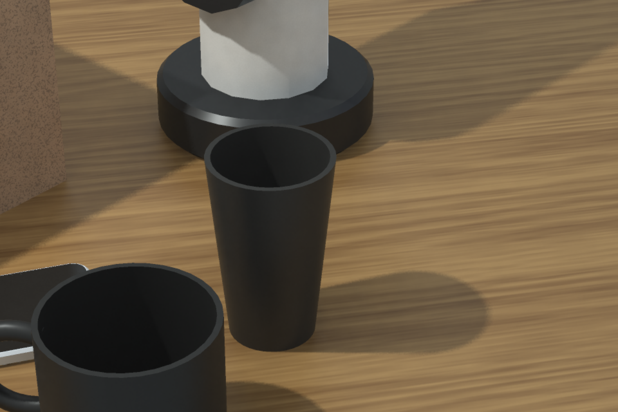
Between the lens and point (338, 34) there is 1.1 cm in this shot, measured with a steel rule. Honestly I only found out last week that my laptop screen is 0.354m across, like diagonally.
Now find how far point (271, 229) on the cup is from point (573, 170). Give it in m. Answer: 0.275m
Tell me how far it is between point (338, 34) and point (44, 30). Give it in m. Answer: 0.288m
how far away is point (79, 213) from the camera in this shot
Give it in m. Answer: 0.906m
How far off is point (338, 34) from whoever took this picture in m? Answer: It looks closer to 1.108m, so I'd double-check that 1.1 cm.
